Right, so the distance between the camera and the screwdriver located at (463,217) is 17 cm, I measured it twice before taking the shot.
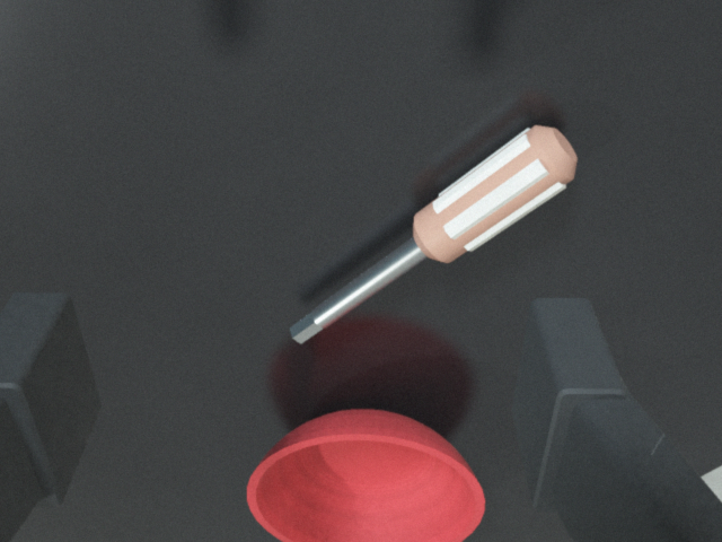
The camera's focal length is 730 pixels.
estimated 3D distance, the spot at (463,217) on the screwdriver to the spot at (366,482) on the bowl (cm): 13.3
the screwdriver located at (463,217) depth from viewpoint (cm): 17
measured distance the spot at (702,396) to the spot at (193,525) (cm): 20.1
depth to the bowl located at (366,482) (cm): 26.5
